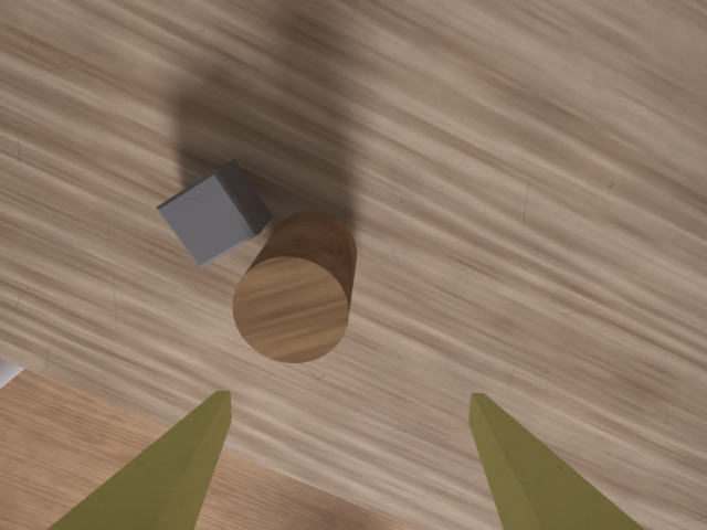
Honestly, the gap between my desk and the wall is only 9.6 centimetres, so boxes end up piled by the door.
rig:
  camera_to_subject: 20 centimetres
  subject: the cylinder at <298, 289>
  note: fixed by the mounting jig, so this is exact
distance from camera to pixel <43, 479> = 144 centimetres
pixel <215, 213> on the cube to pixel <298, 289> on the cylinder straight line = 6 centimetres
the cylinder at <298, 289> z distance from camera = 20 centimetres
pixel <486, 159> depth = 25 centimetres
